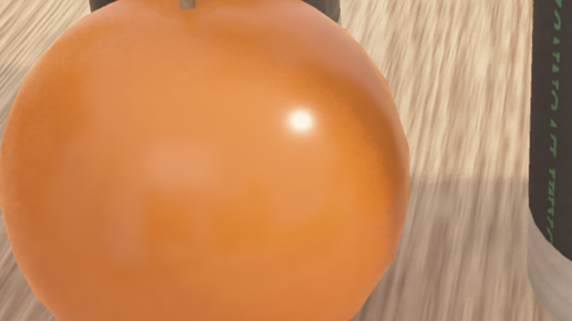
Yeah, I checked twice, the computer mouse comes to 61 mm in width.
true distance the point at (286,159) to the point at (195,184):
13 mm
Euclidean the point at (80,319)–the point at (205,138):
36 mm
